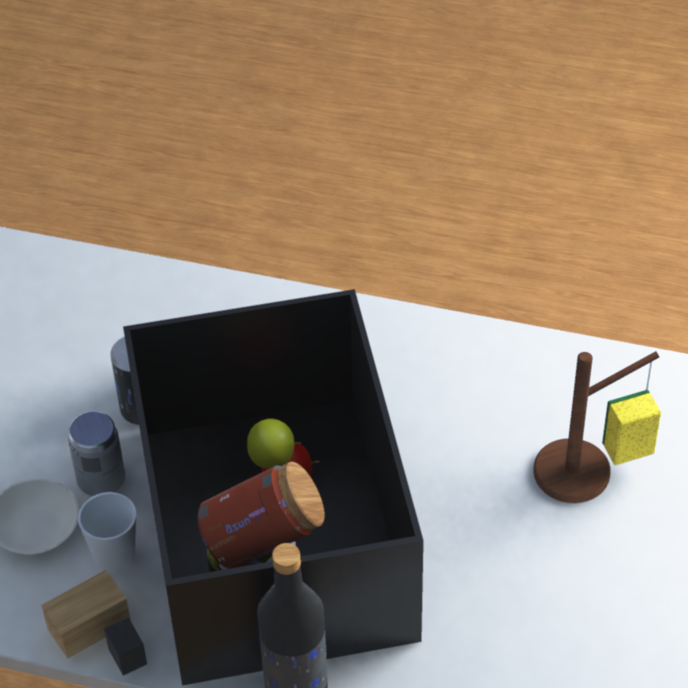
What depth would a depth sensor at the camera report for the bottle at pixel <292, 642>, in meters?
roughly 2.18 m
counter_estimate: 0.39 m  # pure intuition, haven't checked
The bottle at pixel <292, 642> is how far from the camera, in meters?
roughly 2.18 m
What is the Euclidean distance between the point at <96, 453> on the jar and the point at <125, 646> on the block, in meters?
roughly 0.27 m
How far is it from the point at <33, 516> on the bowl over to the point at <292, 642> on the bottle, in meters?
roughly 0.5 m
